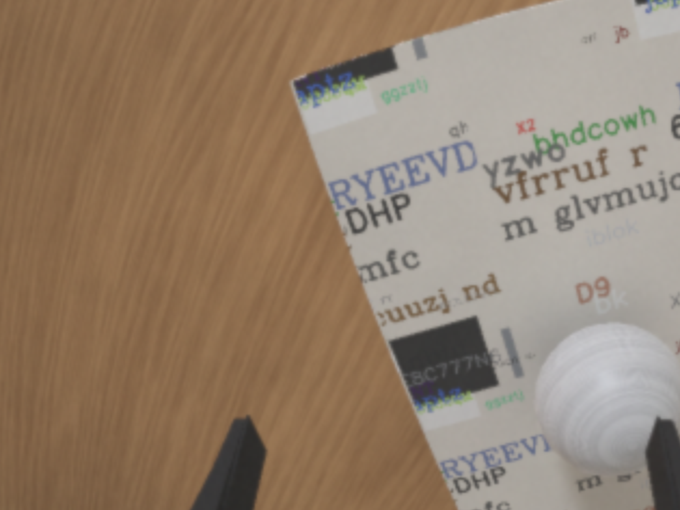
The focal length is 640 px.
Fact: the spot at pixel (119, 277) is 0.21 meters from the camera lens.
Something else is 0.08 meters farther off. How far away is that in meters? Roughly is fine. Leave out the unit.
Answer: 0.29
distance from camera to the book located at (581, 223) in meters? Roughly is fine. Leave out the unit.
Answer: 0.17
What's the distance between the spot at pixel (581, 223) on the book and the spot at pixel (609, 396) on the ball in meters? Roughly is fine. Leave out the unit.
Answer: 0.05
